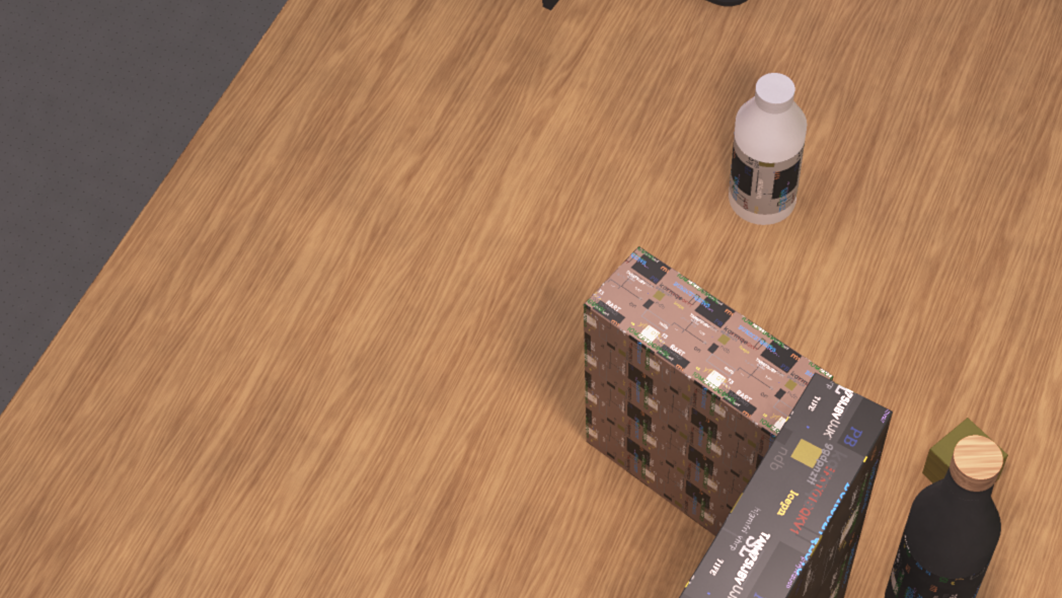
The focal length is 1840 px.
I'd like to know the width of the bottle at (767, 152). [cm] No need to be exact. About 5 centimeters.
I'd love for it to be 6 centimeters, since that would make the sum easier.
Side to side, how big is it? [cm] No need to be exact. About 5 centimeters.
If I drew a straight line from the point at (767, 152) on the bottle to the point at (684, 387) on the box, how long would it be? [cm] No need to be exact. About 28 centimeters.
